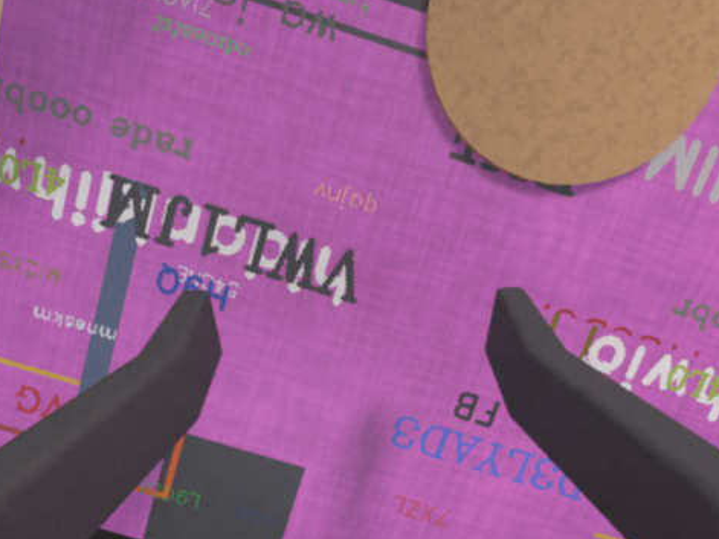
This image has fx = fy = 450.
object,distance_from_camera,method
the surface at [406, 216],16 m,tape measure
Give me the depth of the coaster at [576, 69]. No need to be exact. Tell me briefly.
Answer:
14 centimeters or so.
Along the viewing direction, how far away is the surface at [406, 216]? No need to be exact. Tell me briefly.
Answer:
It looks closer to 16 centimeters, so I'd double-check that 16 m.
